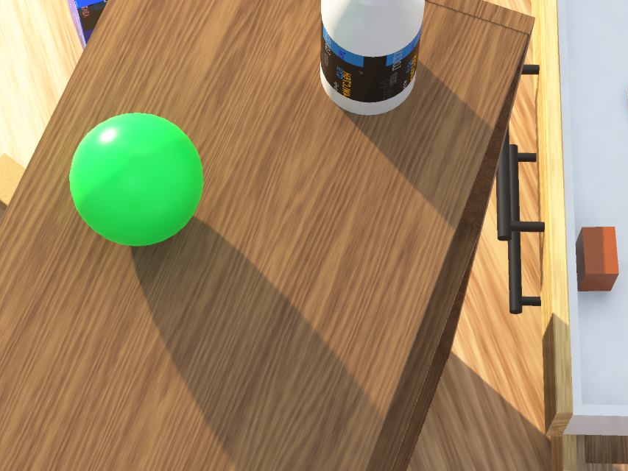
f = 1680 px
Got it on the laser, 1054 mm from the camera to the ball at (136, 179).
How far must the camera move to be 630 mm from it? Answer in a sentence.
It works out to 424 mm.
